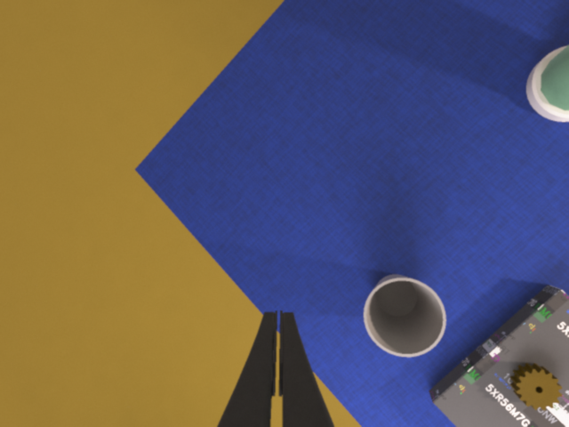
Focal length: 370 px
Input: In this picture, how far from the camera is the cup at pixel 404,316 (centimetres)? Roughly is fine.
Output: 50
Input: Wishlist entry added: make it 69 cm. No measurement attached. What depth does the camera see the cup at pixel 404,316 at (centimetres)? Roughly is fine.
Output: 50
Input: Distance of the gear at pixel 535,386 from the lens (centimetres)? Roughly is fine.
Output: 42
